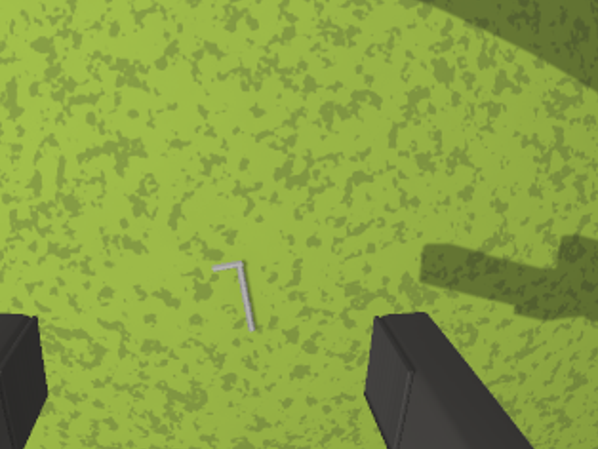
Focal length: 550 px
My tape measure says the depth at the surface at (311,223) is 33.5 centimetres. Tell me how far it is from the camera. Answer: 33.5 centimetres.
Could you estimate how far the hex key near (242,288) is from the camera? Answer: 33.7 centimetres.
